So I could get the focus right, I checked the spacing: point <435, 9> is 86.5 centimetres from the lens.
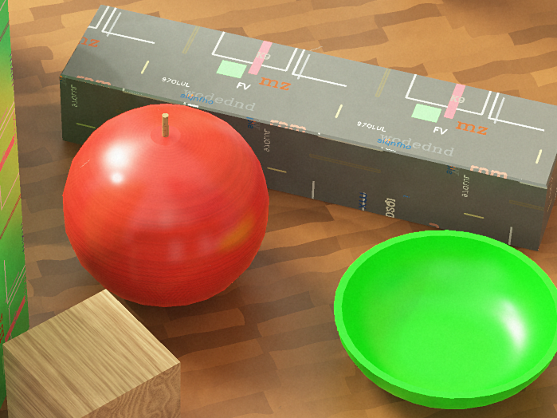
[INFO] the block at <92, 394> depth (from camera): 68.1 centimetres
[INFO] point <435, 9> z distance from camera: 86.5 centimetres
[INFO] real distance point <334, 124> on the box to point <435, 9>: 10.6 centimetres
